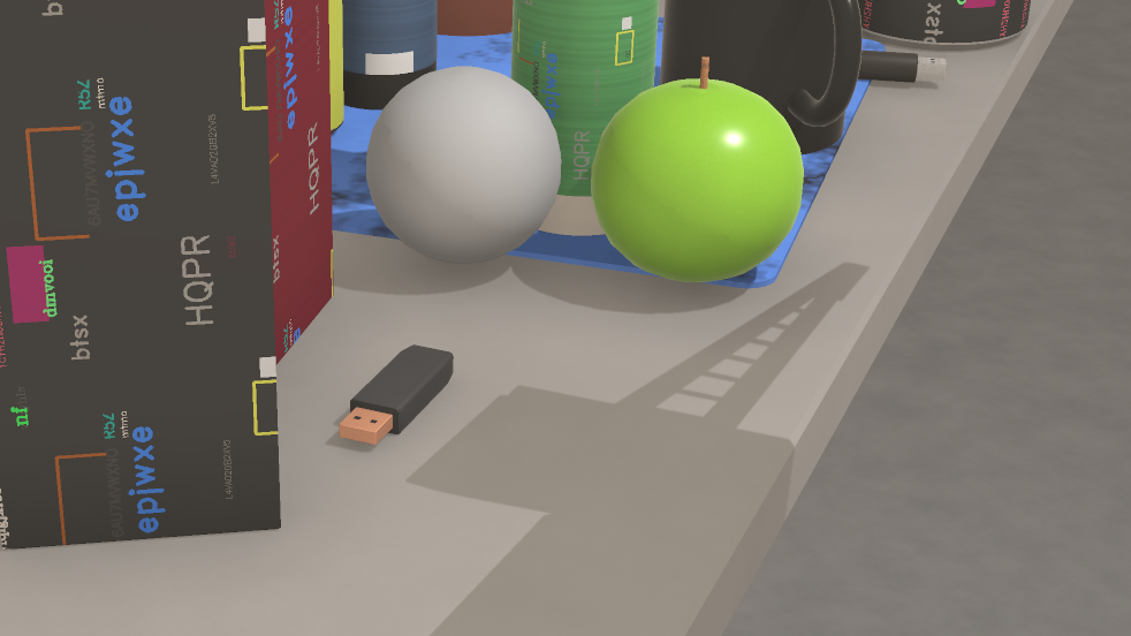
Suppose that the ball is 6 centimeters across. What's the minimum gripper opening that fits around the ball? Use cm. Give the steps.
Actual span = 6.0 cm (your figure)
Answer: 6.0 cm
